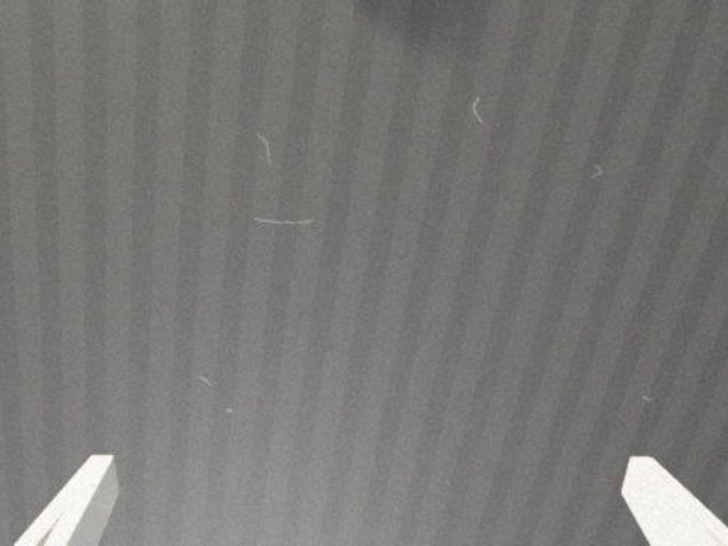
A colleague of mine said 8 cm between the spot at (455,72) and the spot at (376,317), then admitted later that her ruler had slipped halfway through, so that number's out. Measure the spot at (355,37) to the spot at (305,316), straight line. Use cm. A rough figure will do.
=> around 8 cm
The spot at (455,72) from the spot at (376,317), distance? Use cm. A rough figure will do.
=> around 7 cm
